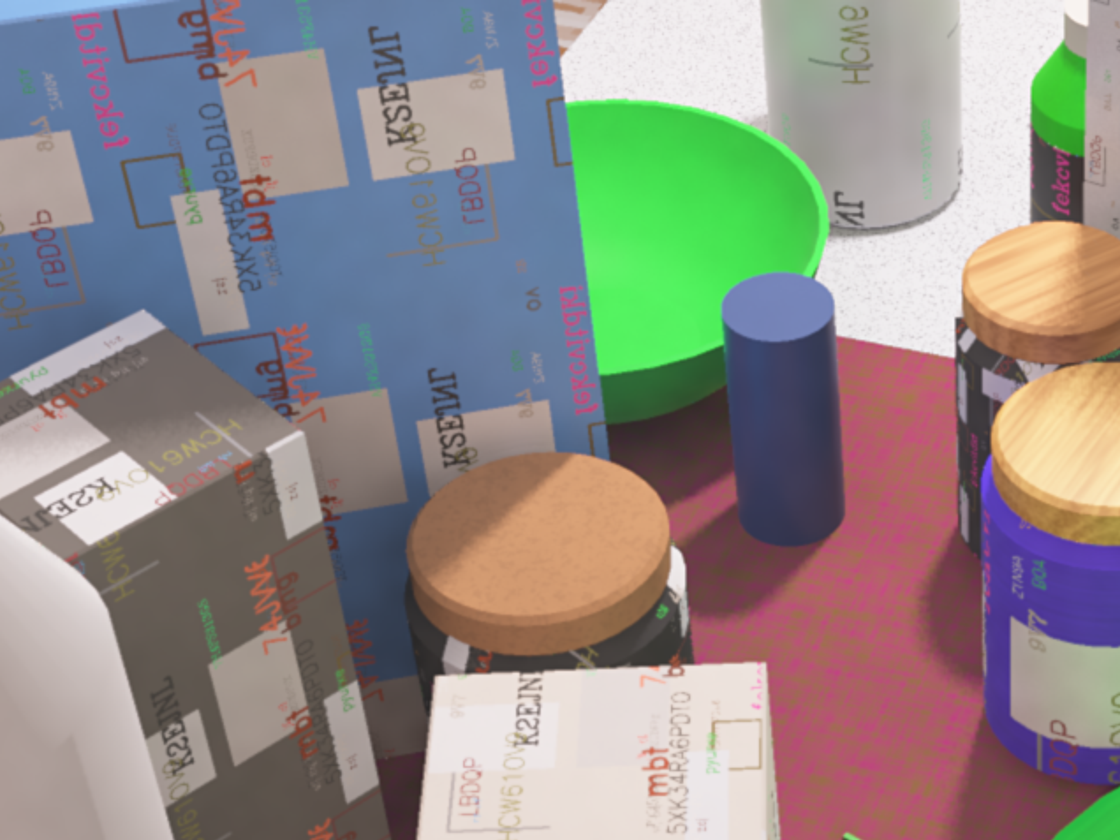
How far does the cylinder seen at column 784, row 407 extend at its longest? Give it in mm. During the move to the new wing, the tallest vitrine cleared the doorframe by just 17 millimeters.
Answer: roughly 93 millimeters
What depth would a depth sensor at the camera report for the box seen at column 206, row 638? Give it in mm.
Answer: roughly 768 millimeters
